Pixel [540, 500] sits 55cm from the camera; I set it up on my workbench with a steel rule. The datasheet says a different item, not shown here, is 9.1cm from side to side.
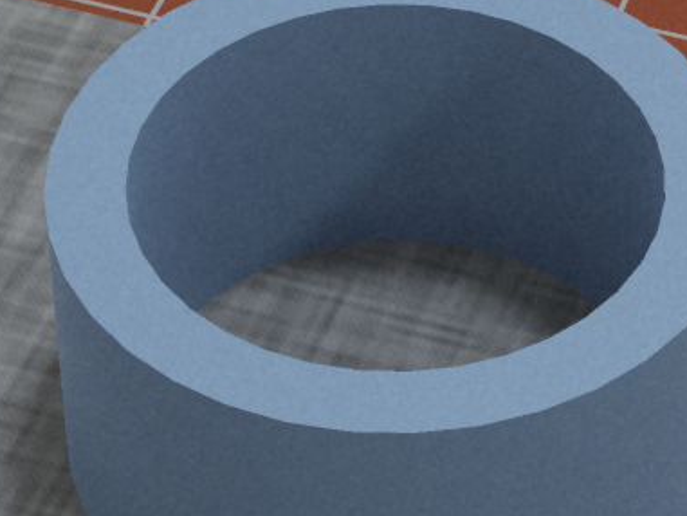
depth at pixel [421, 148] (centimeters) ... 61.7
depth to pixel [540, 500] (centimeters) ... 55
